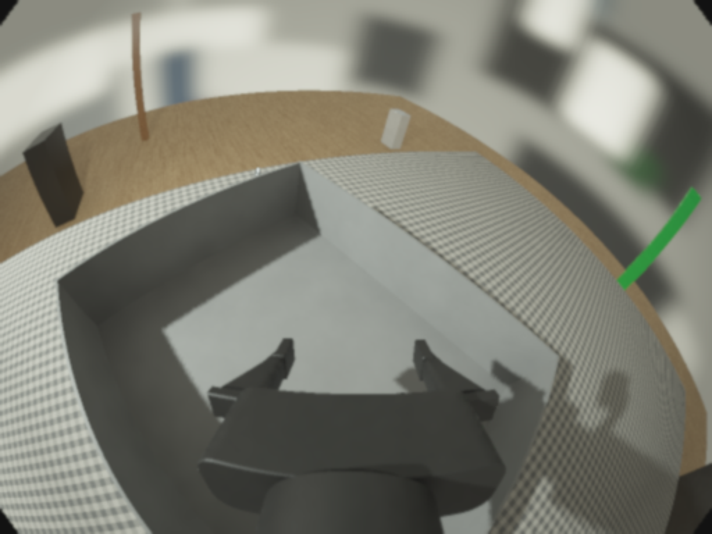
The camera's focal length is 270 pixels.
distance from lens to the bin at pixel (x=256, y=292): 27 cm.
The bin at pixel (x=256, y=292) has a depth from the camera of 27 cm.
